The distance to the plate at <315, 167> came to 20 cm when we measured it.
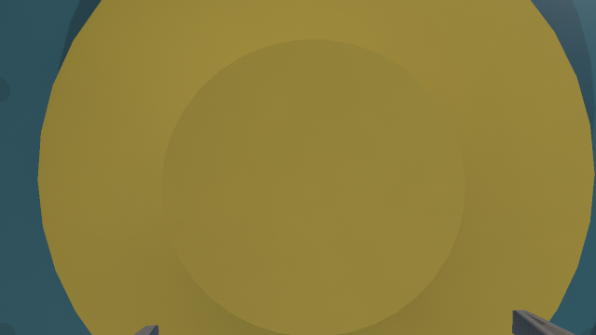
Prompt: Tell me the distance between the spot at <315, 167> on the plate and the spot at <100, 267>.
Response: 11.6 cm.

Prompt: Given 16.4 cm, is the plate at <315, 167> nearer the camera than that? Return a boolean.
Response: False

